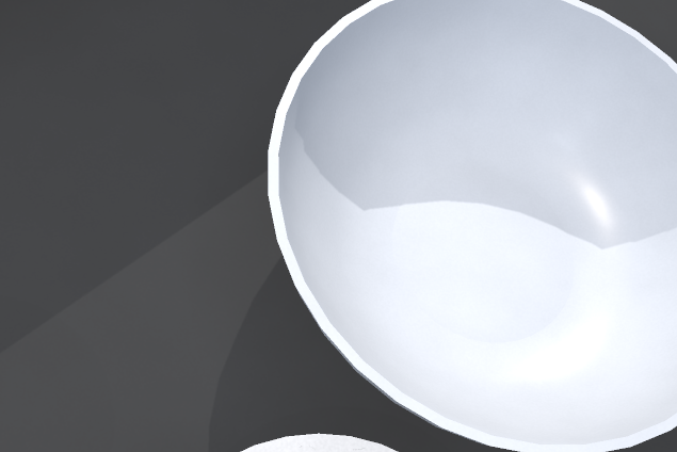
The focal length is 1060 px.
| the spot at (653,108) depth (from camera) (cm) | 36 |
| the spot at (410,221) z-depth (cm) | 36 |
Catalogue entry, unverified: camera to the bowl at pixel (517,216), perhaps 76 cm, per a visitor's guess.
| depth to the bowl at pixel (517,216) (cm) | 37 |
